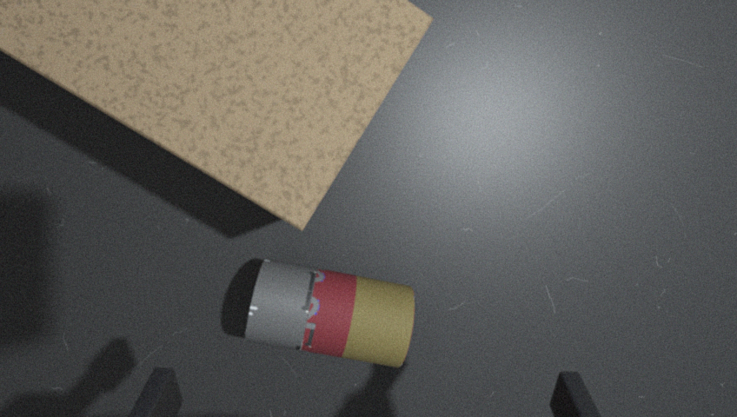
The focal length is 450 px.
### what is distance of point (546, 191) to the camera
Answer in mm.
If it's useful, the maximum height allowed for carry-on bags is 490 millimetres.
200 millimetres

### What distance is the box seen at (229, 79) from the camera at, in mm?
120 millimetres

